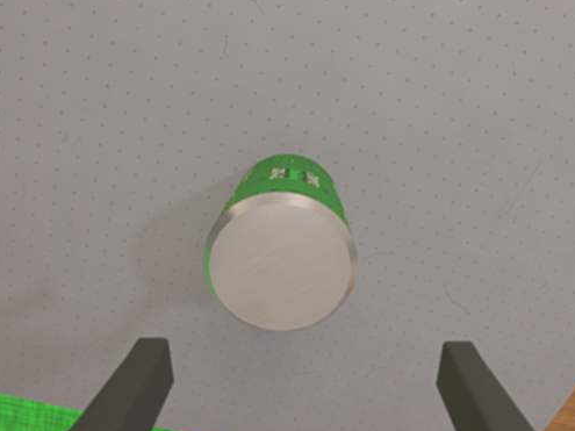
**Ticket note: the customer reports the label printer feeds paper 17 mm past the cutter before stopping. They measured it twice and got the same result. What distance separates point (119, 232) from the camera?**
295 mm.

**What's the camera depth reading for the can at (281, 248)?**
174 mm.

